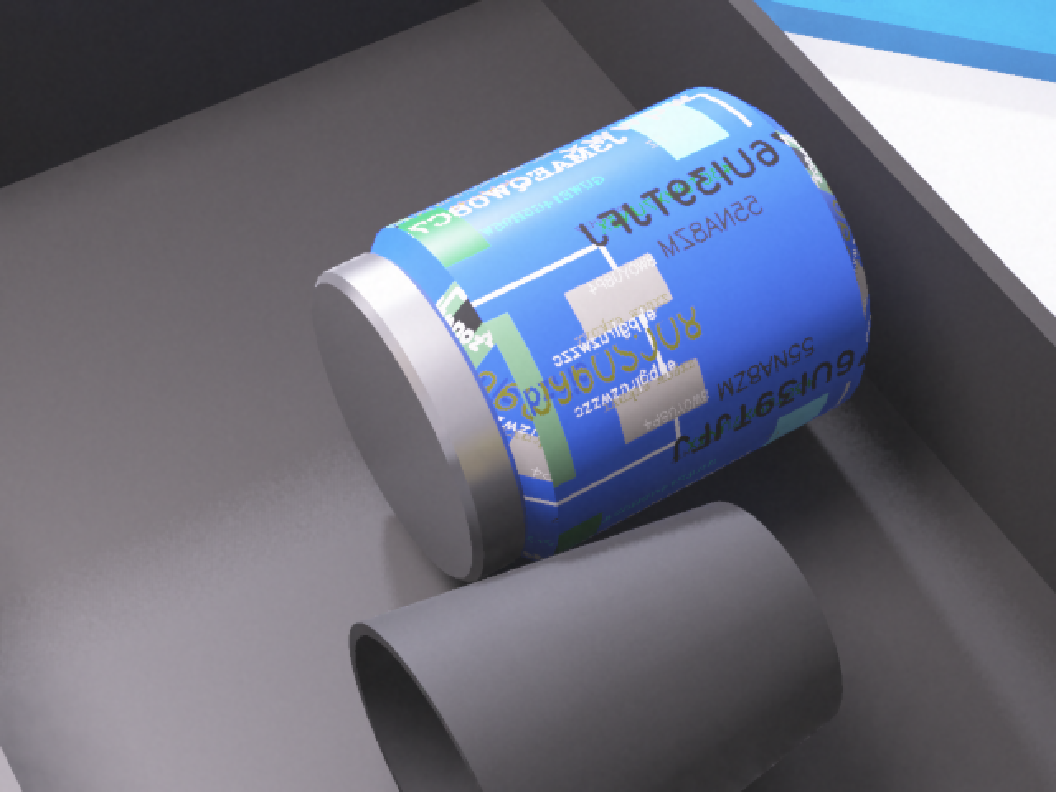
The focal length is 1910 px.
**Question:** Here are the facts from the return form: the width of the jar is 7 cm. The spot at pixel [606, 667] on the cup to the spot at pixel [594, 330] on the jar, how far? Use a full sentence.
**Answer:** The segment joining the spot at pixel [606, 667] on the cup and the spot at pixel [594, 330] on the jar has a length of 6 cm.

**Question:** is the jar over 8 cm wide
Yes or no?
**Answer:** No.

